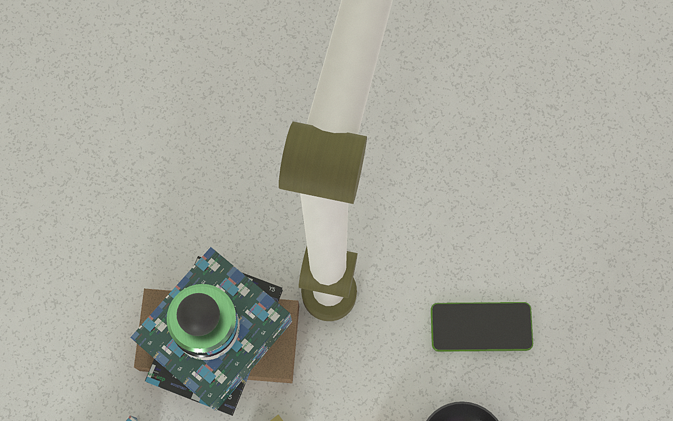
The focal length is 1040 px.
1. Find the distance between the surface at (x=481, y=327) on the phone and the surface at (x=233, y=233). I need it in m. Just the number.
0.38
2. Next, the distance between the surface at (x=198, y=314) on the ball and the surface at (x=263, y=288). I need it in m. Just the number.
0.22
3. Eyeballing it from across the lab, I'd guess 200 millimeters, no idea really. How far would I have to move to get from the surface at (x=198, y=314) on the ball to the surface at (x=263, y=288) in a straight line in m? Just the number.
0.22
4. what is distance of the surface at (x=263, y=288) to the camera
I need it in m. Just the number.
1.43
